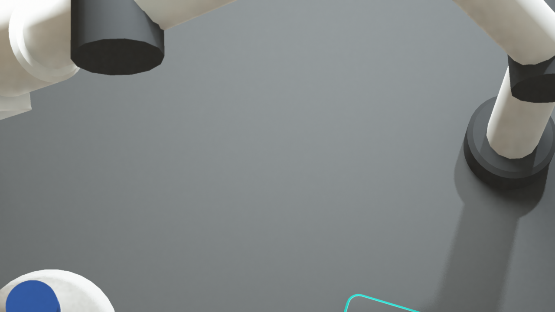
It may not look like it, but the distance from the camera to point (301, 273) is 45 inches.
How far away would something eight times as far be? 360 inches
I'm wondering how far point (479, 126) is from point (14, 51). 15.1 inches
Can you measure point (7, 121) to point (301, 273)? 9.3 inches
